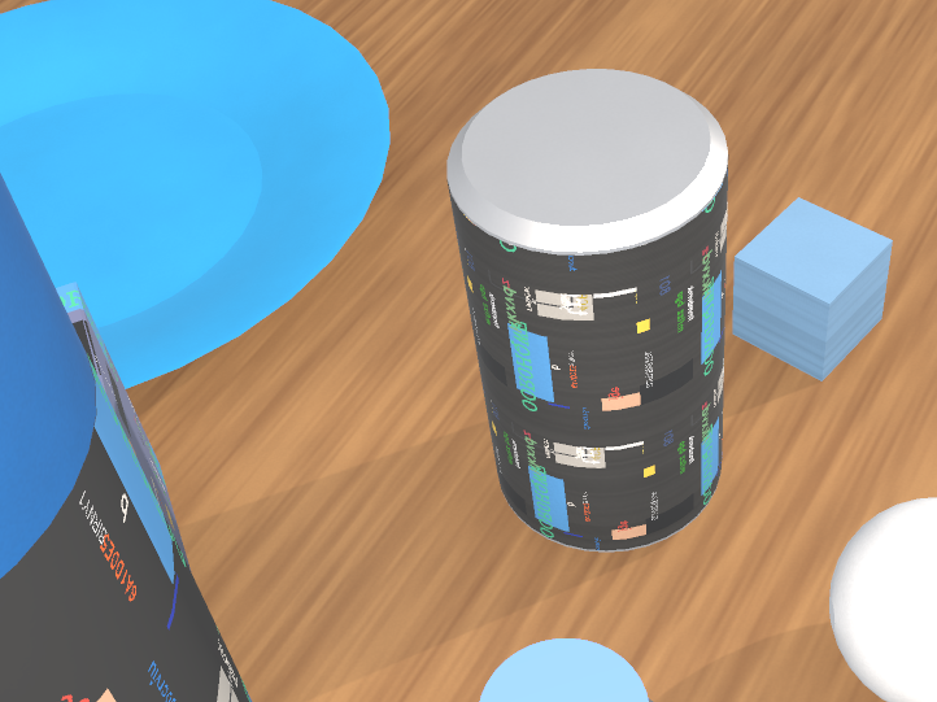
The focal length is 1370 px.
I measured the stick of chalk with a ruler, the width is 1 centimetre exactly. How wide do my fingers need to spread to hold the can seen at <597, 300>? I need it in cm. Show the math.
Depth ≈ 33.9 cm
Edge pixels: (470, 310), (724, 310)
Apparent size = 724 - 470 = 254 px
Real size = depth · apparent size / focal length = 33.9 · 254 / 1370 = 6.3 cm
